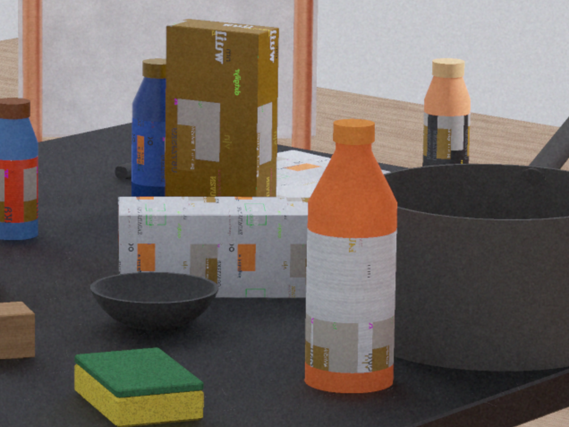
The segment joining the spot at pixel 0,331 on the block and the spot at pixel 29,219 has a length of 1.3 feet.
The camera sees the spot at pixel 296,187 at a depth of 9.8 feet.
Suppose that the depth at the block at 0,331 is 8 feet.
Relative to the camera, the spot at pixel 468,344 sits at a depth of 8 feet.
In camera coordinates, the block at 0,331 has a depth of 8 feet.
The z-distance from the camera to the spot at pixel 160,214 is 8.6 feet.
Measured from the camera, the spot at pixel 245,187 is 9.4 feet away.
